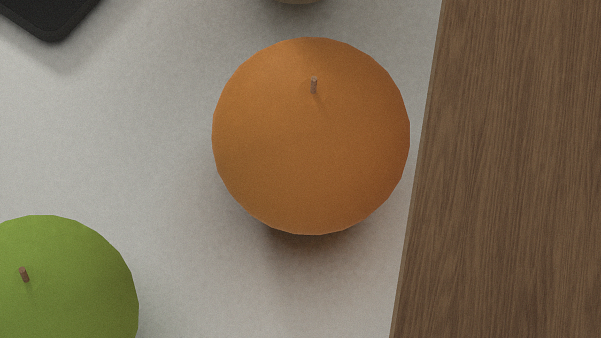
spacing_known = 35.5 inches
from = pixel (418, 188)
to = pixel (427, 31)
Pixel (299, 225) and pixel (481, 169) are 40.3 inches apart.
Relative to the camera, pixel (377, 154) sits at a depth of 23.9 inches.
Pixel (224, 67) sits 27.7 inches from the camera.
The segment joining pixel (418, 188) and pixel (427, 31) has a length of 35.5 inches.
